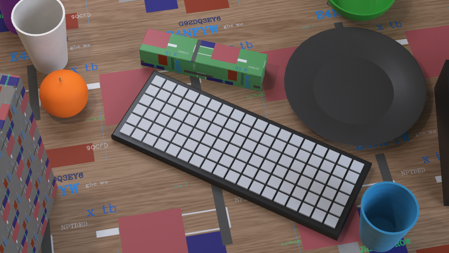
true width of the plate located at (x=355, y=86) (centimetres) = 21.4
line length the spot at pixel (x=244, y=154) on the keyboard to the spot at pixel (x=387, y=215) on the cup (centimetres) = 21.8
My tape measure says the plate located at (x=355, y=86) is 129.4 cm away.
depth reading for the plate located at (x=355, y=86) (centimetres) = 129.4
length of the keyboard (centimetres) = 35.7
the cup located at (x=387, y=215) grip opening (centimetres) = 9.7
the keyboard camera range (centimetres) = 121.5
